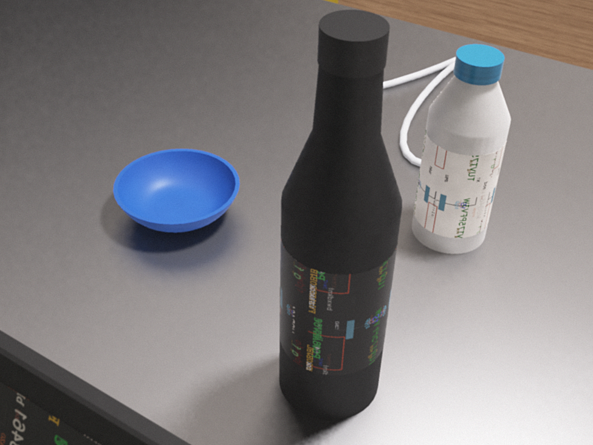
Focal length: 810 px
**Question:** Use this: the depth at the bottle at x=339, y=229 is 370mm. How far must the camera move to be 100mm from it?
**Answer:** That comes to 270mm.

